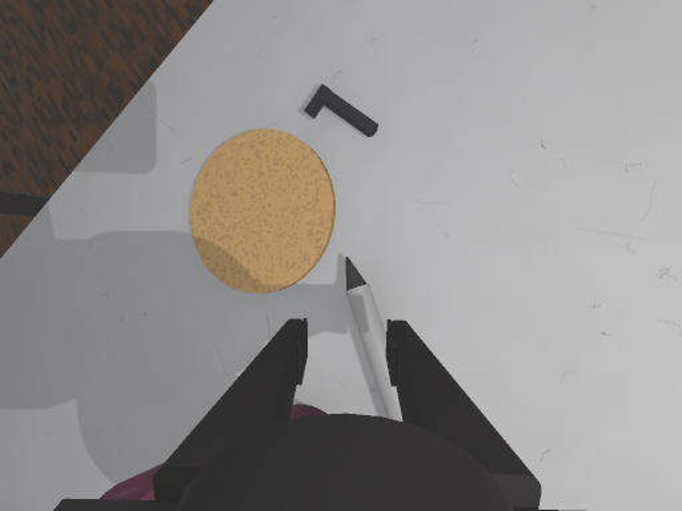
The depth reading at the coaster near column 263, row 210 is 22 cm.
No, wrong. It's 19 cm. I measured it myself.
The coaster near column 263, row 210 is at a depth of 19 cm.
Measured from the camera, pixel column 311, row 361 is 18.3 cm away.
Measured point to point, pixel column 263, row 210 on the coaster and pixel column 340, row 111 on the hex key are 6.1 cm apart.
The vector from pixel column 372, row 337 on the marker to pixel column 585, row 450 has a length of 9.1 cm.
